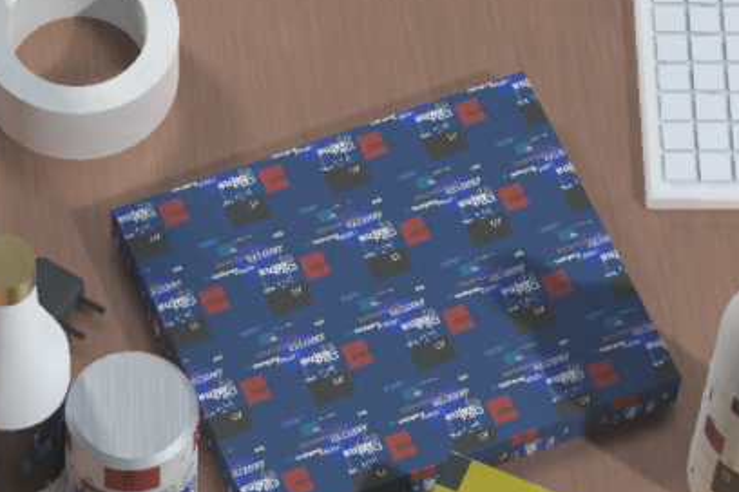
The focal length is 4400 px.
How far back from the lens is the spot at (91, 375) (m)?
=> 2.18
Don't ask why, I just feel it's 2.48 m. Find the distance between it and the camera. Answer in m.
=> 2.18
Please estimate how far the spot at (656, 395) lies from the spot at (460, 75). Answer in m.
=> 0.23
